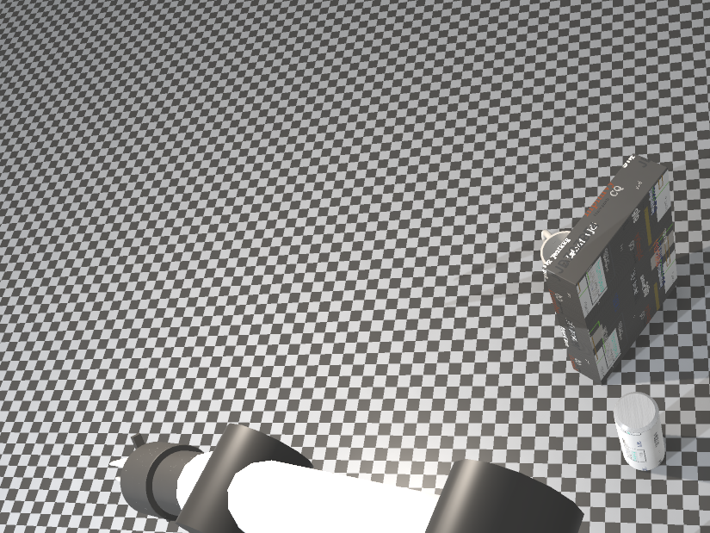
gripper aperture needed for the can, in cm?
5.1 centimeters
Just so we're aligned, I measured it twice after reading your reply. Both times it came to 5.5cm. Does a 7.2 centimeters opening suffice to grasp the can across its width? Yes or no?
Yes
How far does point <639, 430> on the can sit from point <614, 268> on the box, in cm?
21.1 centimeters
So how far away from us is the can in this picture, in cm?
113.6 centimeters
